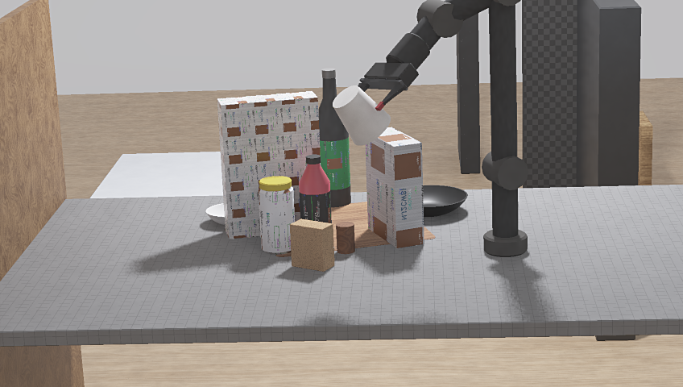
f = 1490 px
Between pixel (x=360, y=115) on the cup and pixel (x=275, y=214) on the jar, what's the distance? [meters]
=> Around 0.33 m, point to point.
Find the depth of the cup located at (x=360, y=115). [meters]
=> Close to 2.72 m.
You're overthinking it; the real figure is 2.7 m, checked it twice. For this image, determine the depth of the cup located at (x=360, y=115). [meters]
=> Depth: 2.7 m.
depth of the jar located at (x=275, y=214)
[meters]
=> It's 2.92 m away.
